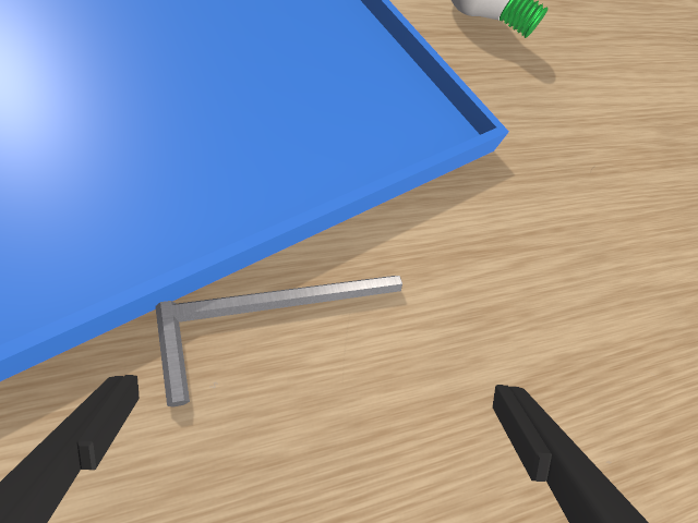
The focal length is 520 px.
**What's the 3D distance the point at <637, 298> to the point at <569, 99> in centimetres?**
The distance is about 9 centimetres.

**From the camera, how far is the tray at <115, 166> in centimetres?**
14 centimetres from the camera.

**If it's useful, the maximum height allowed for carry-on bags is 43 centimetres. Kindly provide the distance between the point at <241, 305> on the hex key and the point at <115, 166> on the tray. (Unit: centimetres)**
That's roughly 6 centimetres.

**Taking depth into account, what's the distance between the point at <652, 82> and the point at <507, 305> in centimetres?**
Just about 16 centimetres.

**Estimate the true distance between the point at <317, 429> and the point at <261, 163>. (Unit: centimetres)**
Estimated: 8 centimetres.

